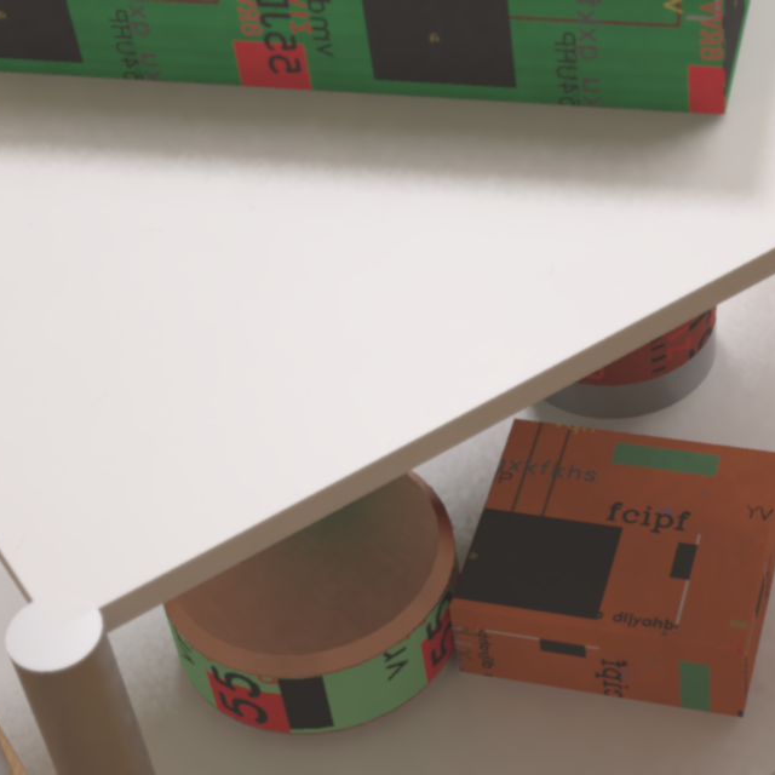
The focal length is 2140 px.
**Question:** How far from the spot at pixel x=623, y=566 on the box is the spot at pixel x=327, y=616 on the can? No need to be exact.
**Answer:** About 3 inches.

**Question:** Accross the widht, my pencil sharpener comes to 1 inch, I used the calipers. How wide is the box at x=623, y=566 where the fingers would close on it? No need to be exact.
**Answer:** About 3 inches.

